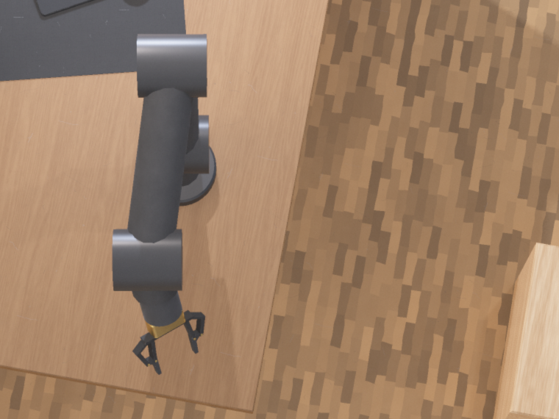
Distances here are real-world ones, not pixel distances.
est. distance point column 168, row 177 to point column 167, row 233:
0.1 meters
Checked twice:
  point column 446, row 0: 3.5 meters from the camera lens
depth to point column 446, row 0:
3.5 meters
